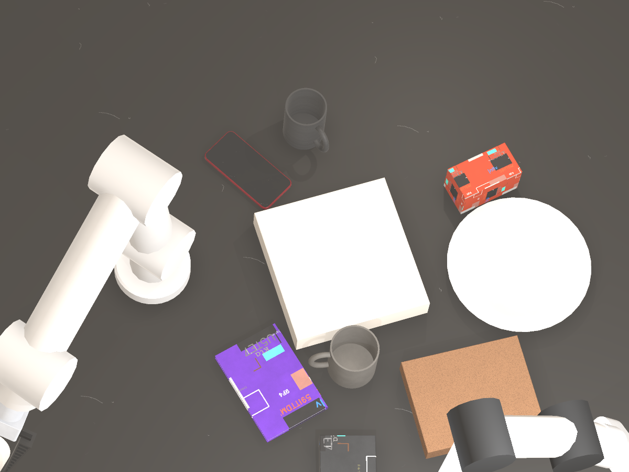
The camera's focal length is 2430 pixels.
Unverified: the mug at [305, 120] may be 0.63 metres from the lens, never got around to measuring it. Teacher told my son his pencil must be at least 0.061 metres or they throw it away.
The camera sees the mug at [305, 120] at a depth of 4.52 metres.
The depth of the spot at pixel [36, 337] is 3.92 metres.
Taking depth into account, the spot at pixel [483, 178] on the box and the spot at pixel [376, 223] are 0.21 metres apart.
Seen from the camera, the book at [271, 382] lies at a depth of 4.3 metres.
